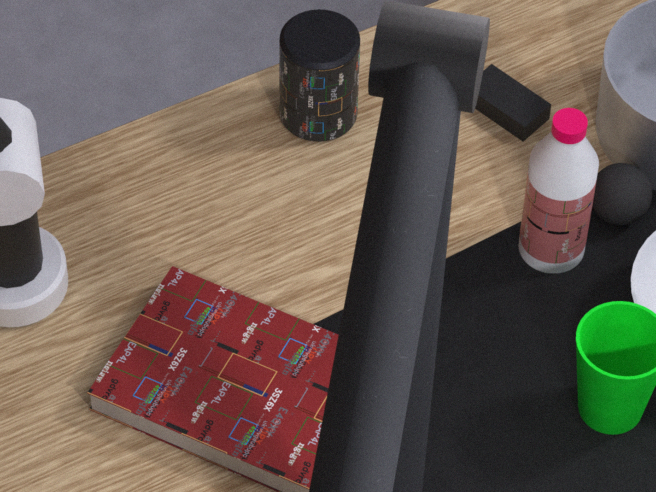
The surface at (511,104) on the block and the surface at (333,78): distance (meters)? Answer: 0.19 metres
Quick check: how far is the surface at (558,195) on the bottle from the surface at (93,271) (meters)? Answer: 0.43 metres
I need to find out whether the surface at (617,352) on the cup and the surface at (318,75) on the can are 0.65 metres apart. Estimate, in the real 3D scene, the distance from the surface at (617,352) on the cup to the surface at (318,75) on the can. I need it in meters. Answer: 0.37 metres
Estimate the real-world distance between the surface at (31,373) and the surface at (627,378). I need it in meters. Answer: 0.52 metres
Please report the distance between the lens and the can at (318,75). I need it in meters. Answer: 2.19 metres
